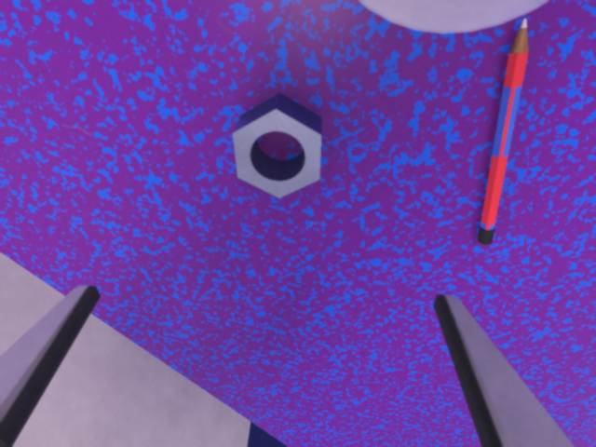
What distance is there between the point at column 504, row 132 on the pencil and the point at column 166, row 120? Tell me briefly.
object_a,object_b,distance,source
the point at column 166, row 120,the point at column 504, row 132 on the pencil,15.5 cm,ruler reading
15.5 cm
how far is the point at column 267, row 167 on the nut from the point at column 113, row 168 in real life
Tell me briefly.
I get 8.4 cm.
